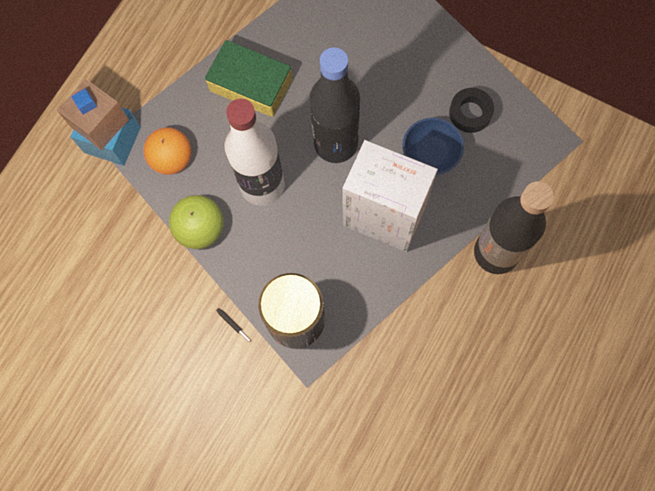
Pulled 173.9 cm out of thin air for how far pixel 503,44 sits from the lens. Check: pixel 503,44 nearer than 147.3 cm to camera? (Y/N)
N
